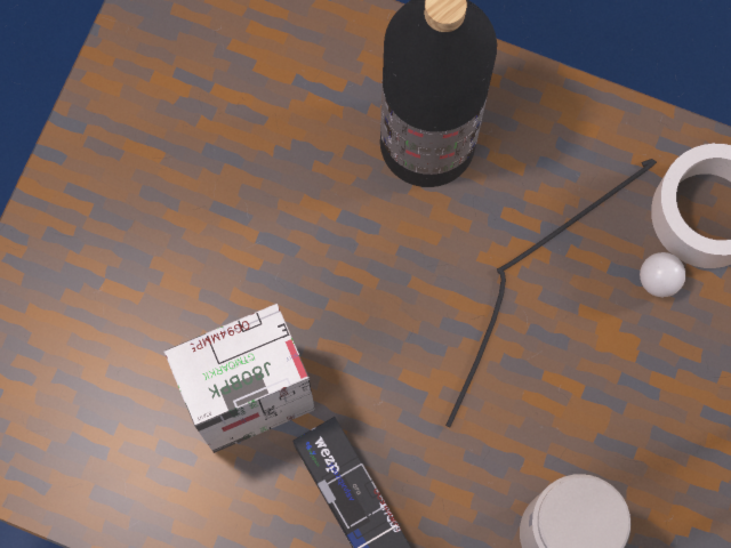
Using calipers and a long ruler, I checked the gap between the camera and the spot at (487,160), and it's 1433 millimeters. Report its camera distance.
1433 millimeters.
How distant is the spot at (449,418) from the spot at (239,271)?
It comes to 230 millimeters.
